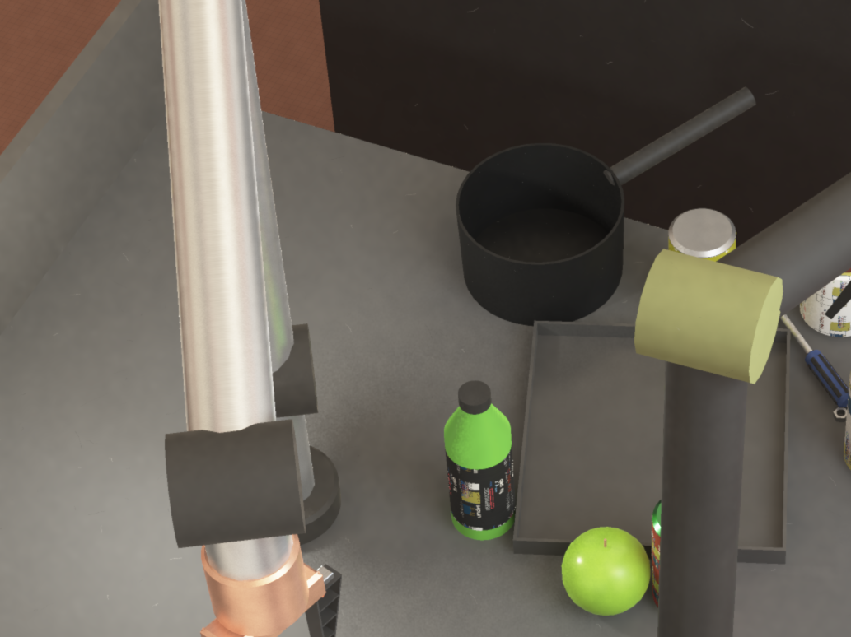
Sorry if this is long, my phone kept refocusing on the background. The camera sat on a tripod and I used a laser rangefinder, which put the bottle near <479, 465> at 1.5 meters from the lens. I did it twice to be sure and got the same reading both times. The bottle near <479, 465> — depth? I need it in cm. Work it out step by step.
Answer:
Depth ≈ 150.0 cm (from the question)
There's nothing to calculate: the depth is 150.0 cm.
